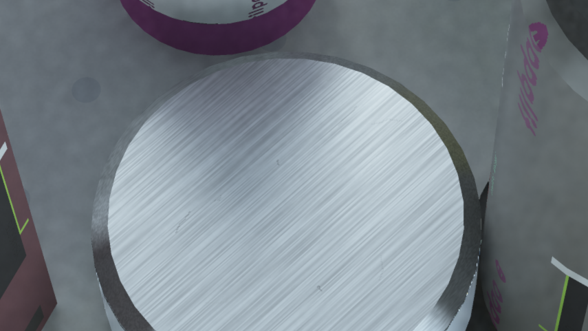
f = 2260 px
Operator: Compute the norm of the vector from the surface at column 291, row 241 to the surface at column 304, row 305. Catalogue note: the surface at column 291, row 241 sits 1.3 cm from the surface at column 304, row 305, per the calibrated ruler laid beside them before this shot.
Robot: I get 1.3 cm.
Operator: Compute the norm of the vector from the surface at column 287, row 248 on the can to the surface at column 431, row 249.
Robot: It comes to 2.6 cm.
